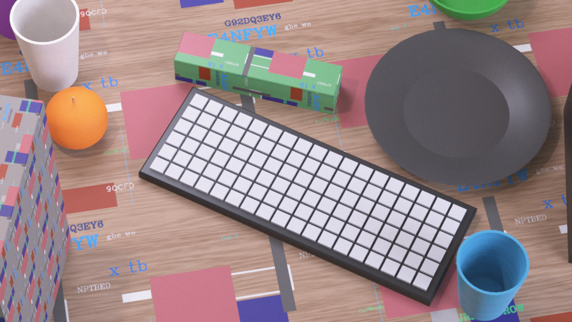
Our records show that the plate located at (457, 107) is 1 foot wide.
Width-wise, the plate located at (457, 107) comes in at 1 foot.
